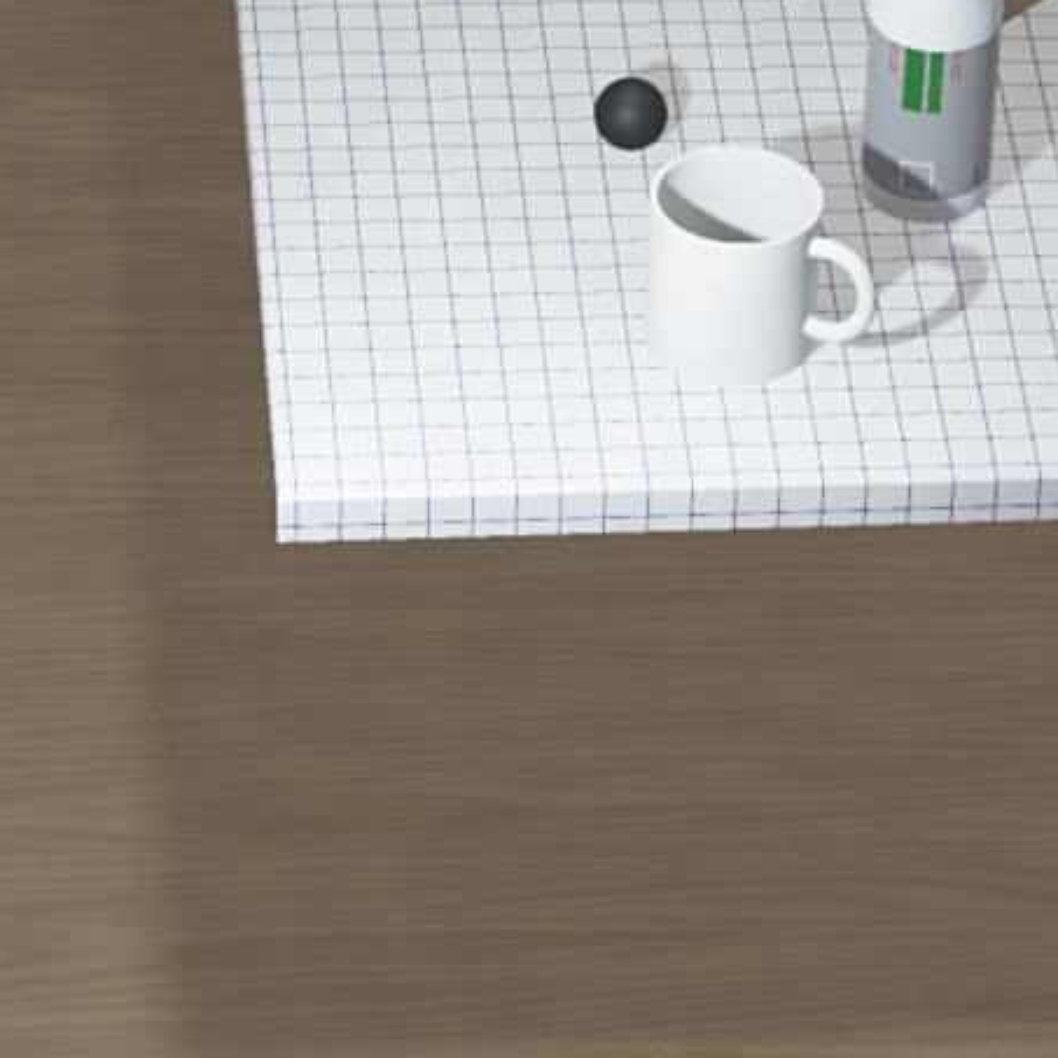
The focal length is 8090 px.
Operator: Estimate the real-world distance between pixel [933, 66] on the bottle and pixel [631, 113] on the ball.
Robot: approx. 0.18 metres
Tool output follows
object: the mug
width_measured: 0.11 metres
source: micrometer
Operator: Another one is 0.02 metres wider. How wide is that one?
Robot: 0.13 metres
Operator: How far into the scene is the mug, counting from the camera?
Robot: approx. 4.02 metres
